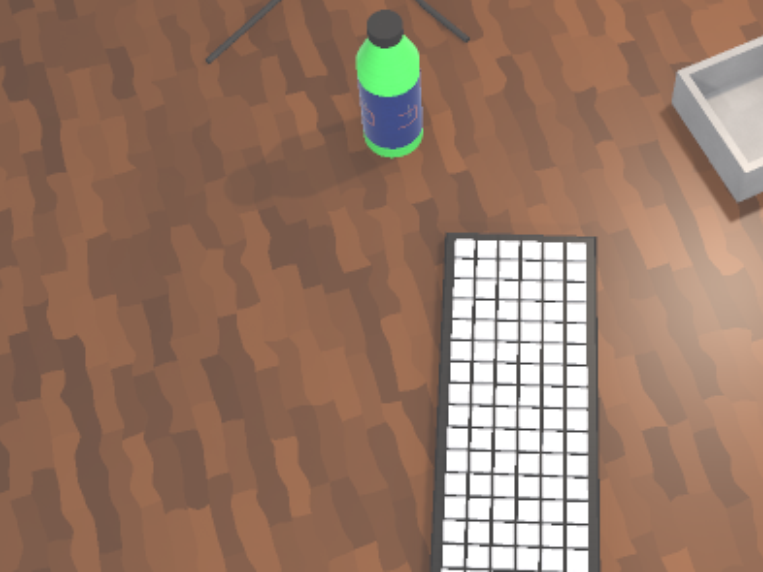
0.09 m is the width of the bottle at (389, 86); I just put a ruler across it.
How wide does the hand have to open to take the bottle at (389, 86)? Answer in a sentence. For the bottle at (389, 86), the width is 0.09 m.
